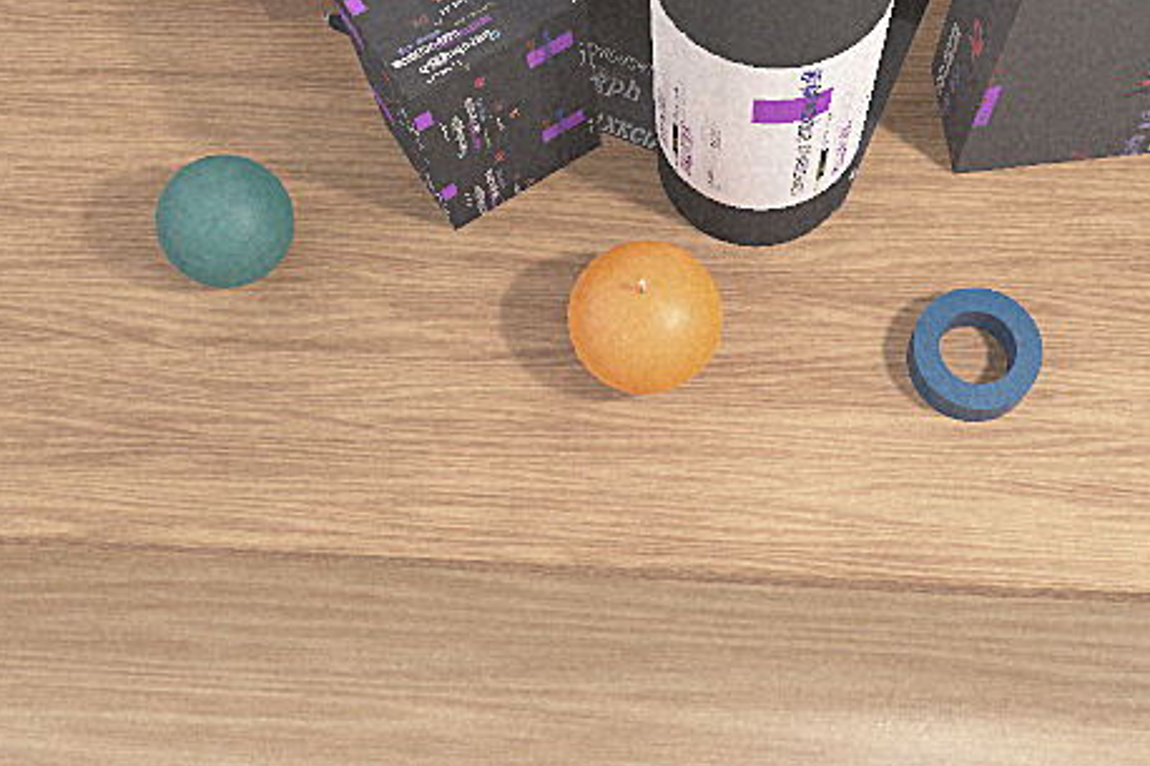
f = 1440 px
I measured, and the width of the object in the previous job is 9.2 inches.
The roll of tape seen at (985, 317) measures 2.1 inches across.
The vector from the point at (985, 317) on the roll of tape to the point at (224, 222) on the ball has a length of 12.5 inches.
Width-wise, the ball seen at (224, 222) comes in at 2.1 inches.
